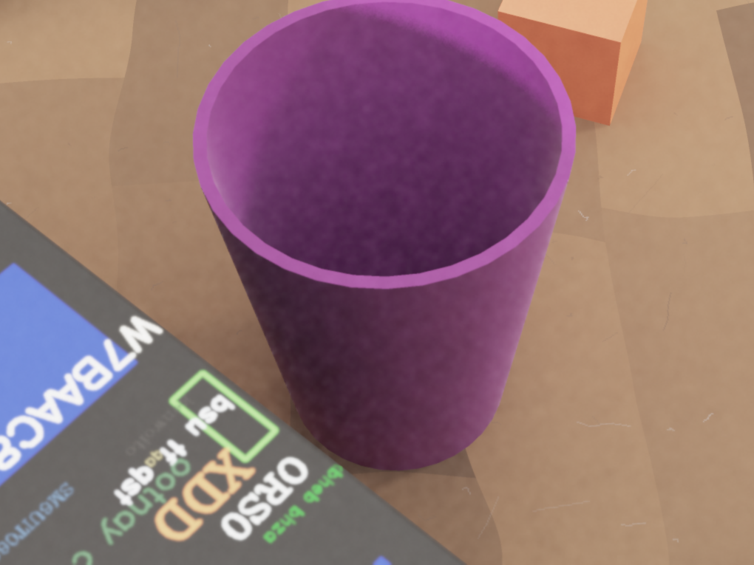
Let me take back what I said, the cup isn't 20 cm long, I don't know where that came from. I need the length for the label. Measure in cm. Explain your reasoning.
Distance ≈ 38.0 cm
Edge pixels: (324, 1), (497, 405)
Span in the image = √((497 − 324)² + (405 − 1)²) = 439 px
Focal length ≈ 1530 px
Real span = distance × span in the image ÷ focal length = 38.0 × 439 ÷ 1530 = 10.9 cm
